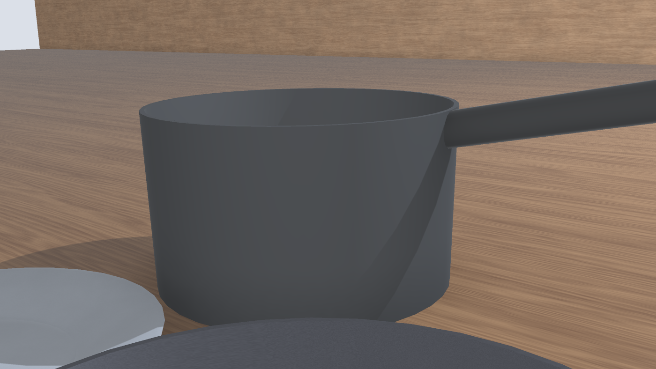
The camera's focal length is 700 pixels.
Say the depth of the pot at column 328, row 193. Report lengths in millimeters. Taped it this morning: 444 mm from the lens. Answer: 444 mm
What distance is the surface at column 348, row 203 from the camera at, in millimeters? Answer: about 449 mm
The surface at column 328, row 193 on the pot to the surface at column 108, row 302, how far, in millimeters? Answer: about 176 mm
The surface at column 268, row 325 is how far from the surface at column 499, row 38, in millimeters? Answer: about 3166 mm
